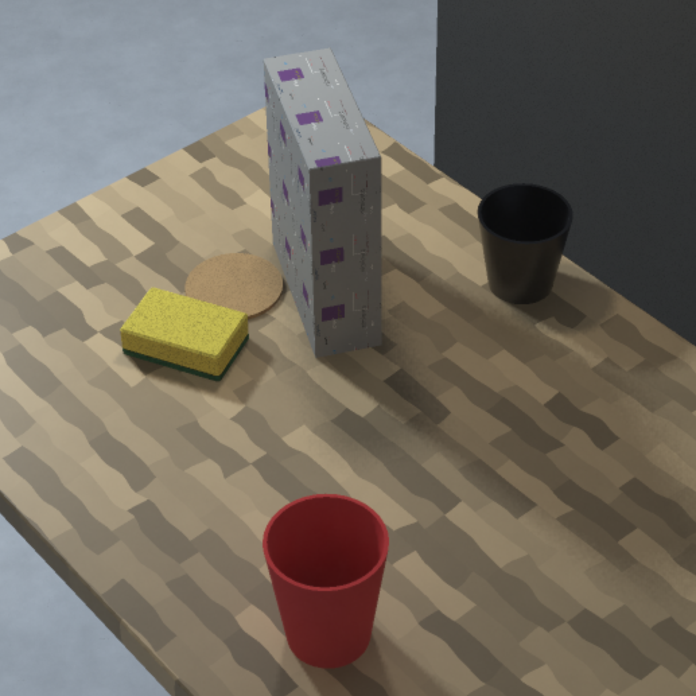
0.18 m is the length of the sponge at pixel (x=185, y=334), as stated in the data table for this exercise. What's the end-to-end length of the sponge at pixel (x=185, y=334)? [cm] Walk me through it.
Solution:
Actual span = 18.0 cm (your figure)
No estimate is needed, so the answer is 18.0 cm.
